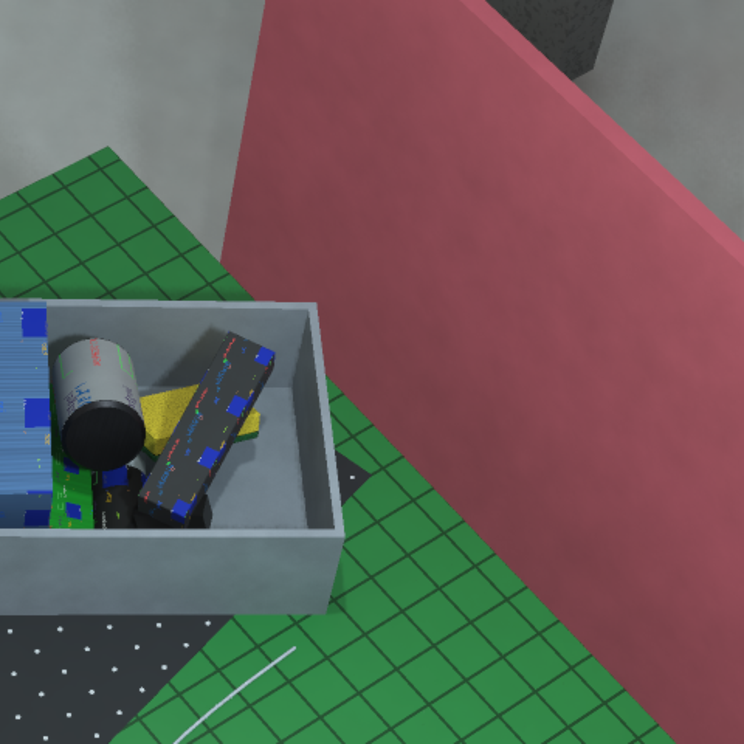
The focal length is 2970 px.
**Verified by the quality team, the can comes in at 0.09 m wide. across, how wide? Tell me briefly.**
The true width of the can is 0.09 m.

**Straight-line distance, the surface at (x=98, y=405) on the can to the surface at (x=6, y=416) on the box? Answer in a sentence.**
In the real scene, the surface at (x=98, y=405) on the can and the surface at (x=6, y=416) on the box are separated by 0.1 m, point to point.

